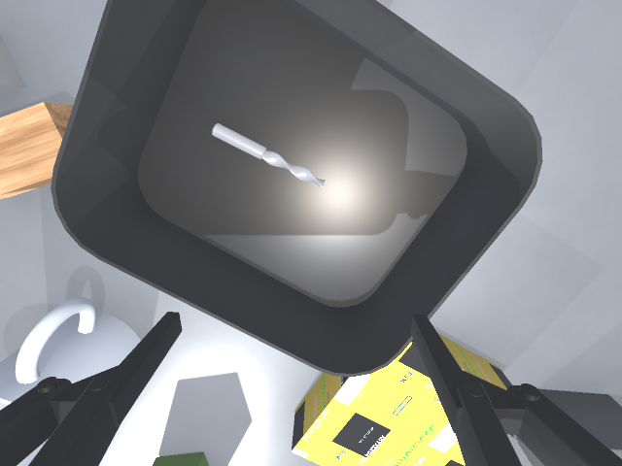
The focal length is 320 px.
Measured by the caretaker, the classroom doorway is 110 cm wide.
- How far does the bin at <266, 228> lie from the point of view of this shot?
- 22.3 cm
